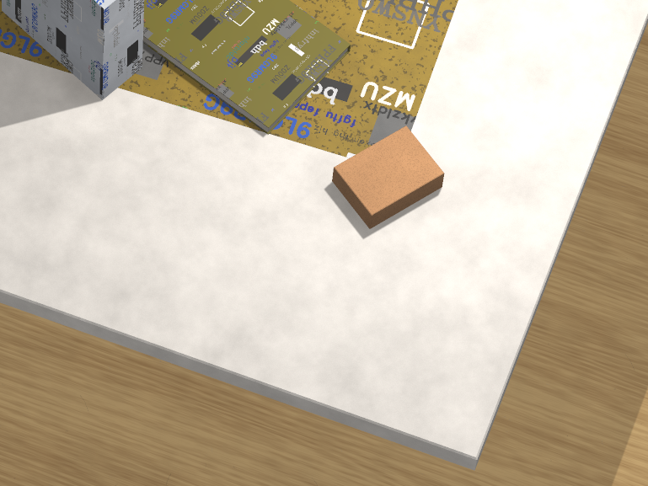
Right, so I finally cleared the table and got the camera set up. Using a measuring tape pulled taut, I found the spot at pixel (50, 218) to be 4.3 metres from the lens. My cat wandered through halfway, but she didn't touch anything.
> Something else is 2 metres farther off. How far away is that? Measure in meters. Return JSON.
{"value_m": 6.3}
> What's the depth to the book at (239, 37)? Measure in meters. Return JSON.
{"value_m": 4.41}
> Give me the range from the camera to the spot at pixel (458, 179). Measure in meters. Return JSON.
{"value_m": 4.35}
